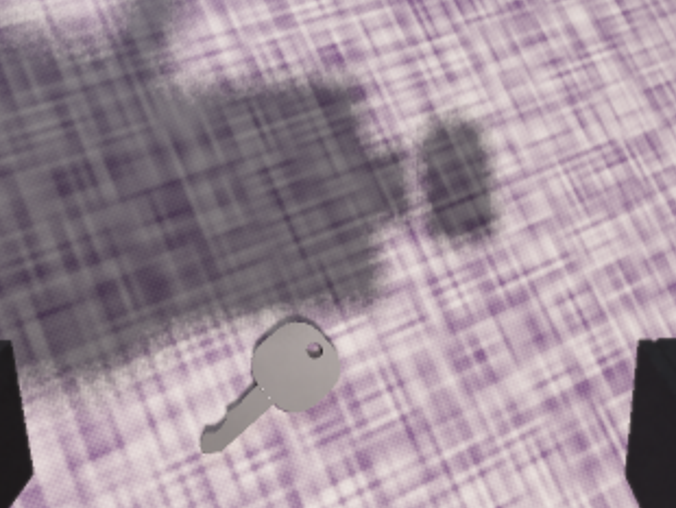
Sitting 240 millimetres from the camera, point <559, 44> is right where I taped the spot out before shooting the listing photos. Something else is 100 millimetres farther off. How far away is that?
340 millimetres
